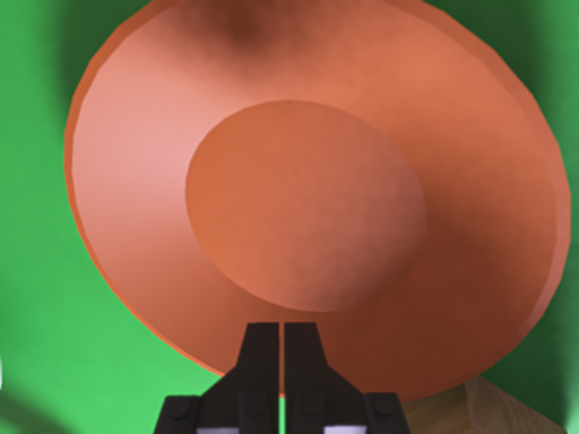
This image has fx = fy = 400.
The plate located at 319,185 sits 13.2 cm from the camera.
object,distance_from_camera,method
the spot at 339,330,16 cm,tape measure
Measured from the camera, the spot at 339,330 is 16 cm away.
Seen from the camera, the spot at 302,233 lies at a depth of 14.4 cm.
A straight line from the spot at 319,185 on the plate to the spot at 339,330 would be 6.3 cm long.
